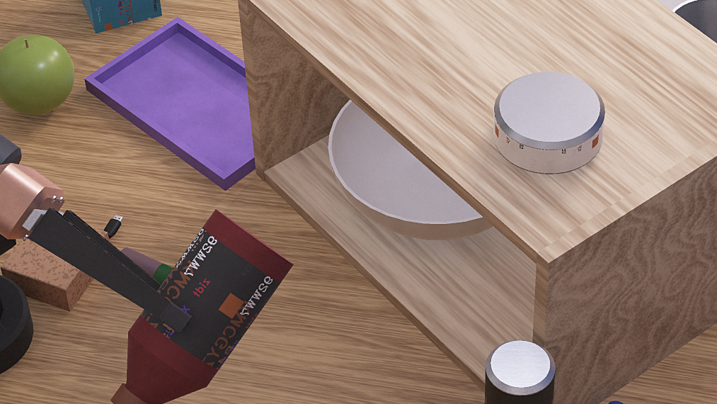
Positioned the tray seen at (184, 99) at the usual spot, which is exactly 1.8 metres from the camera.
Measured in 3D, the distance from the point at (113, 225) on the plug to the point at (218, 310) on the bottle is 0.51 metres.
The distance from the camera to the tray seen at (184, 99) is 1.8 metres.
